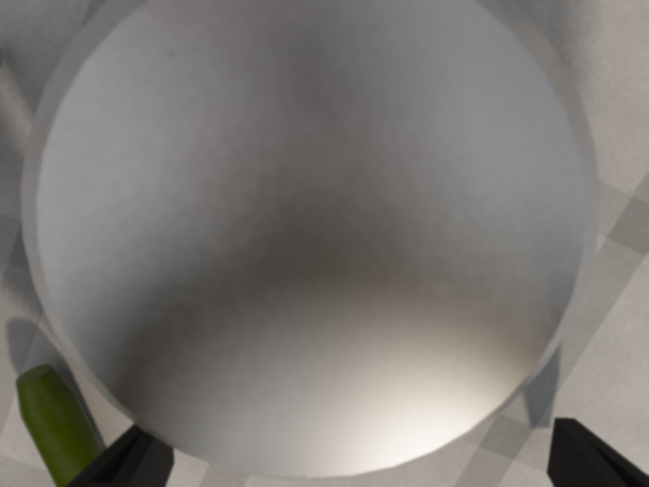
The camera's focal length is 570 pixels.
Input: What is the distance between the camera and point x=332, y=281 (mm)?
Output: Point x=332, y=281 sits about 82 mm away.
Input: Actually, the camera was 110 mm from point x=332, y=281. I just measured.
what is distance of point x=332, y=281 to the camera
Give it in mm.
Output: According to the information above, 110 mm.
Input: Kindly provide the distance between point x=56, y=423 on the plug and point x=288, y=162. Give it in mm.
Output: 106 mm
